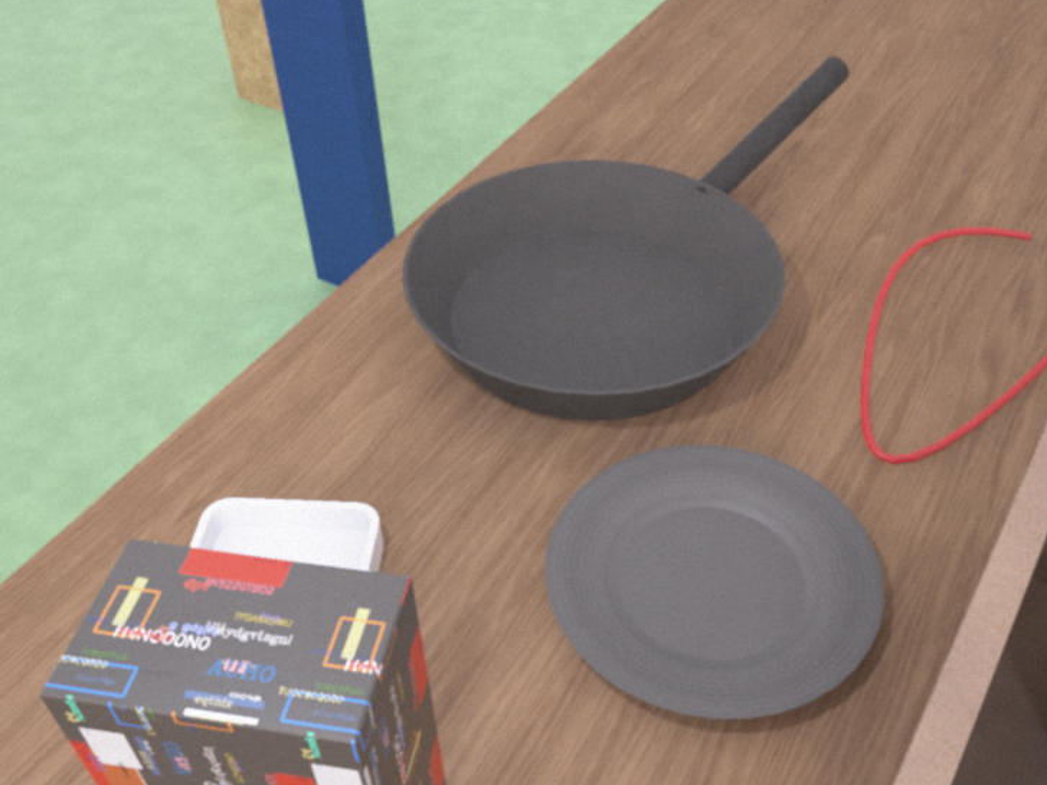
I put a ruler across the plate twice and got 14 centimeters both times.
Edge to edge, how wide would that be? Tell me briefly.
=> 14 centimeters
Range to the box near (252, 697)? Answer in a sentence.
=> The camera is 26.3 centimeters from the box near (252, 697).
